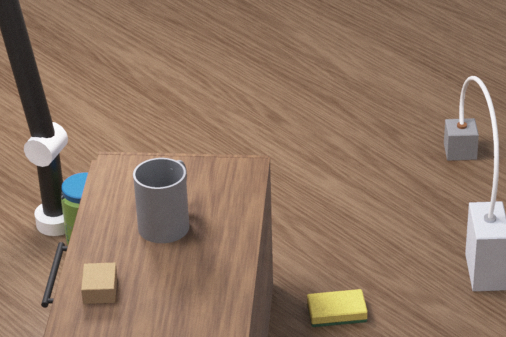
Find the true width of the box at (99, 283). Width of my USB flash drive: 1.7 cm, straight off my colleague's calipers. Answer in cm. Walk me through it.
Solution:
Depth ≈ 229.5 cm
Edges: (82, 283), (116, 282)
Apparent span = √((116 - 82)² + (283 - 282)²) = 34 px
Focal length ≈ 1580 px
Physical span = depth · apparent span / focal length = 229.5 · 34 / 1580 = 4.9 cm
